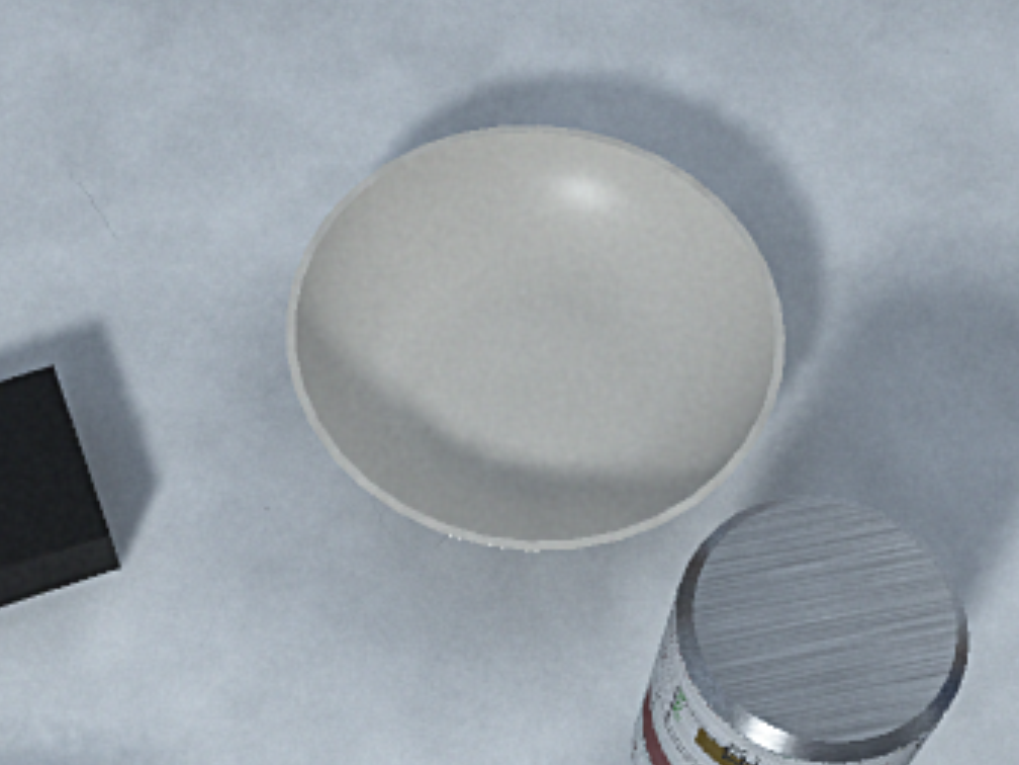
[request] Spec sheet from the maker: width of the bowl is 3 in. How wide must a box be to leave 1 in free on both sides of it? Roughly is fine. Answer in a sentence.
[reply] That would be 5 in.
